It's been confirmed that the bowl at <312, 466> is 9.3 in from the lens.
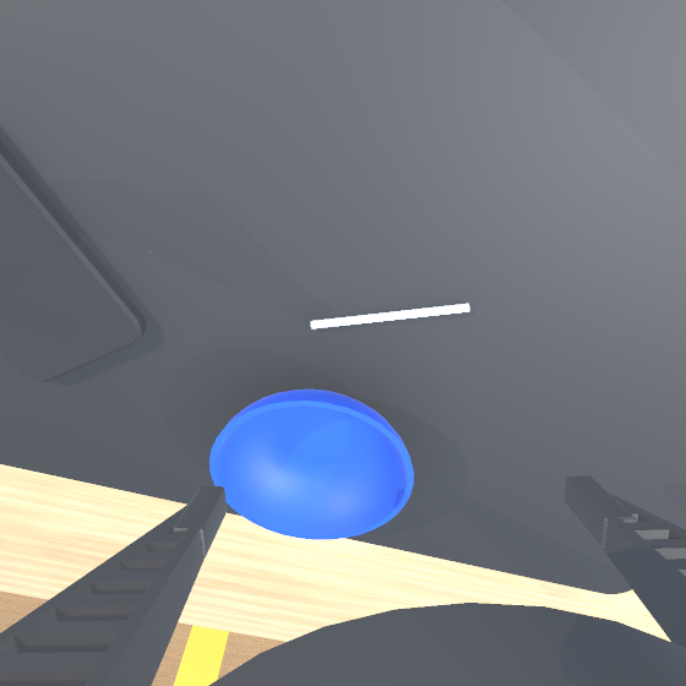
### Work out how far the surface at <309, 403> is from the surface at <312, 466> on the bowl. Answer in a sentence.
The direct distance between the surface at <312, 466> on the bowl and the surface at <309, 403> works out to 2.9 in.

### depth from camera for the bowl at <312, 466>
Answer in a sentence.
In camera coordinates, the bowl at <312, 466> has a depth of 9.3 in.

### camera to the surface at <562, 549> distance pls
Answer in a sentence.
The camera sees the surface at <562, 549> at a depth of 10.7 in.

